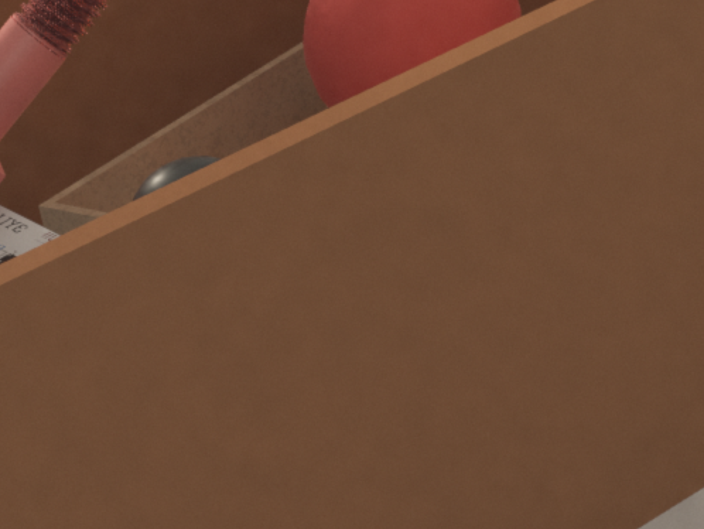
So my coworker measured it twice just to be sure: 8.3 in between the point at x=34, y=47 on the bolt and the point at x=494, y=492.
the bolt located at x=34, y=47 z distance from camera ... 40.6 in.
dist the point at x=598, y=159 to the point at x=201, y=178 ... 6.4 in.
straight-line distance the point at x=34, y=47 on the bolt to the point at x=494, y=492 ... 8.3 in.
